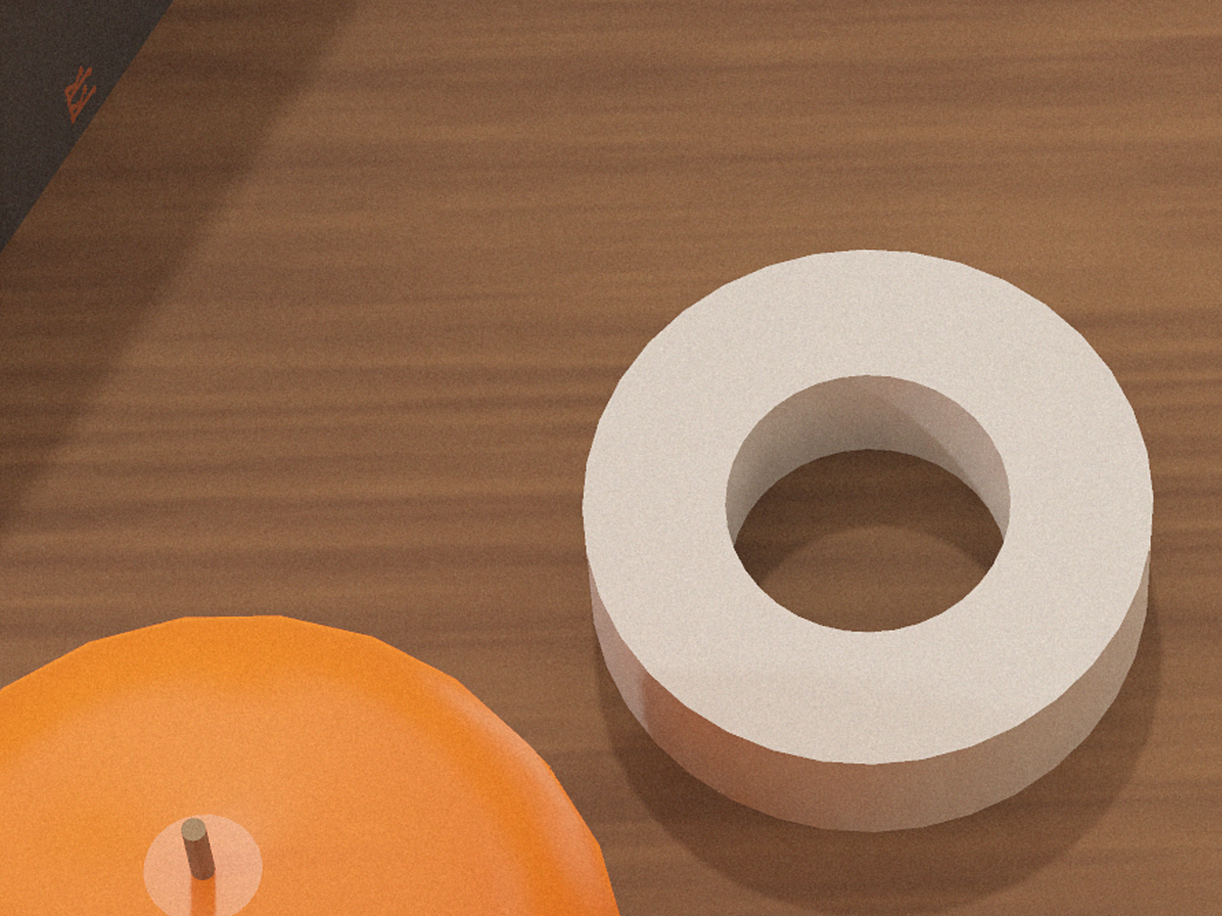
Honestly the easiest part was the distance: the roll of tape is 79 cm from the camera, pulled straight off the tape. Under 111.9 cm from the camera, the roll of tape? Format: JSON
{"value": true}
